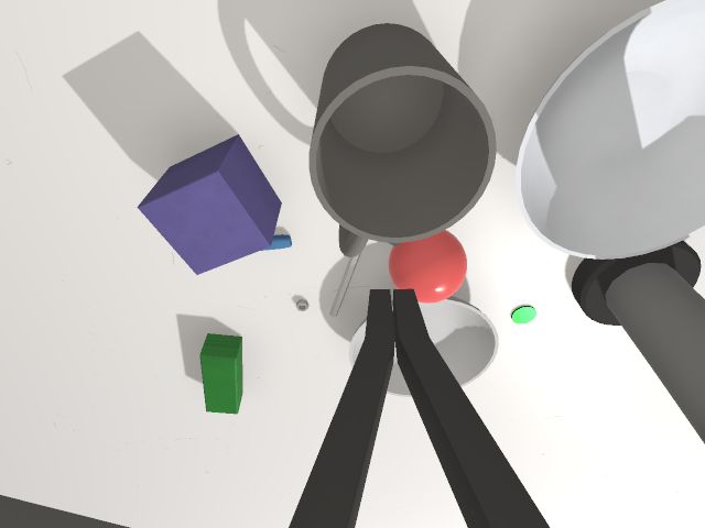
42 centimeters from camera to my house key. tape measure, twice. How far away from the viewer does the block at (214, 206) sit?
23.9 centimeters or so.
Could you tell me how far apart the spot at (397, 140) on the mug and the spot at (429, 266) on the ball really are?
About 8.6 centimeters apart.
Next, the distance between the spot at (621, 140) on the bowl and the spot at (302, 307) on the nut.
Just about 26.8 centimeters.
